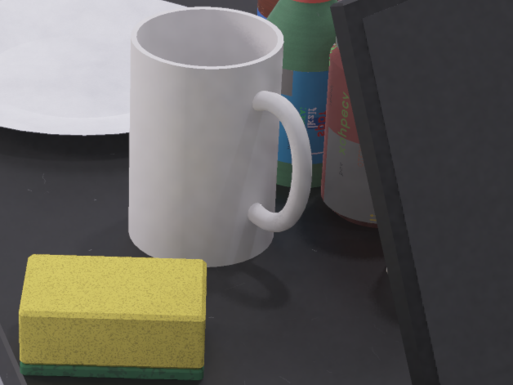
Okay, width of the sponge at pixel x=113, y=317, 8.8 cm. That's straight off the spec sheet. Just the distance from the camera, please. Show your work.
Real span = 8.8 cm, as given
Edge pixels: (19, 314), (205, 320)
Span in the image = √((205 - 19)² + (320 - 314)²) = 186 px
Focal length ≈ 2030 px
Depth = focal length × real span / span in the image = 2030 × 8.8 / 186 = 96.0 cm
